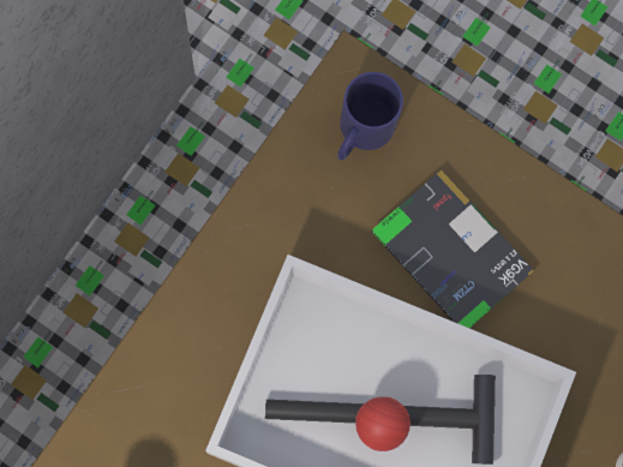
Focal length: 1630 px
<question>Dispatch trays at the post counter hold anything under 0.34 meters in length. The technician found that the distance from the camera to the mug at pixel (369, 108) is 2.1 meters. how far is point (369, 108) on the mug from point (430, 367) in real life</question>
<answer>0.34 meters</answer>
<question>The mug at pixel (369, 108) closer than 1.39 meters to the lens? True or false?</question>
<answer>false</answer>
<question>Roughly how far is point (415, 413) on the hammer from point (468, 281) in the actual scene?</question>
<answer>0.18 meters</answer>
